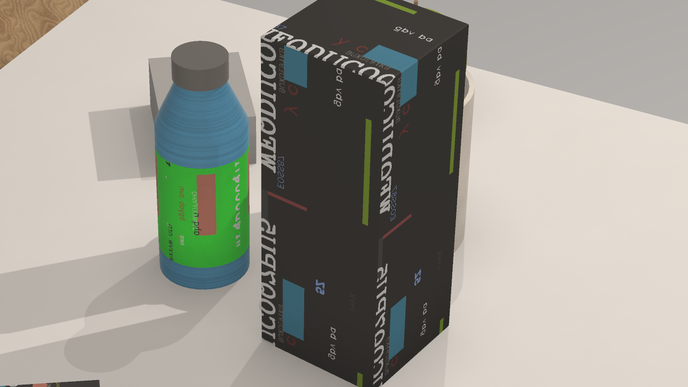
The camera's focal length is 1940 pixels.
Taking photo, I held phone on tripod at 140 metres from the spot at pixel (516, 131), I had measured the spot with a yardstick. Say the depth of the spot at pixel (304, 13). about 0.942 metres
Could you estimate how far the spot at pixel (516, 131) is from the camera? 140 metres can't be right. It looks like about 1.205 metres.
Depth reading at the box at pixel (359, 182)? about 0.929 metres
